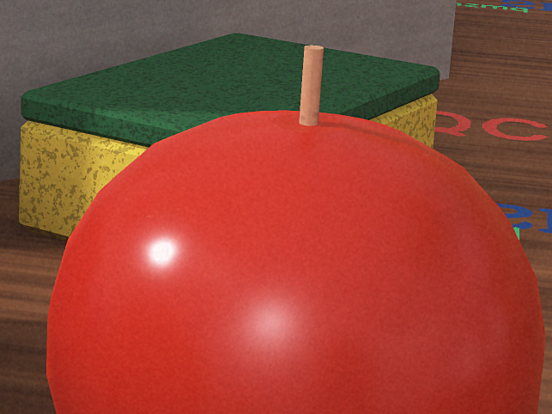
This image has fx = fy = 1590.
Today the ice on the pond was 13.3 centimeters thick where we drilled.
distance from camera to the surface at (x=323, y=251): 18.8 centimeters
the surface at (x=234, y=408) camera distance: 18.5 centimeters
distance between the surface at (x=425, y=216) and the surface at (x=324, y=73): 18.3 centimeters
